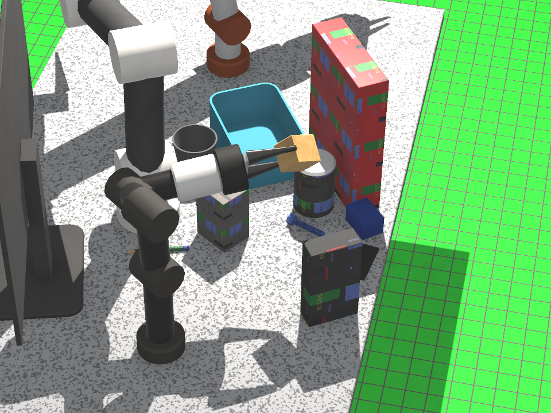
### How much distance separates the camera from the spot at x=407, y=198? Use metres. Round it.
3.8

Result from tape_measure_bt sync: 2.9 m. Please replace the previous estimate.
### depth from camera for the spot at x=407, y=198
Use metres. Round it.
2.9

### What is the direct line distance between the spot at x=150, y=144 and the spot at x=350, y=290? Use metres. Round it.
0.3

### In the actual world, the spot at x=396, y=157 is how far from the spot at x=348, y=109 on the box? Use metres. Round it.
0.2

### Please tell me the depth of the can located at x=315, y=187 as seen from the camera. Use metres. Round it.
2.1

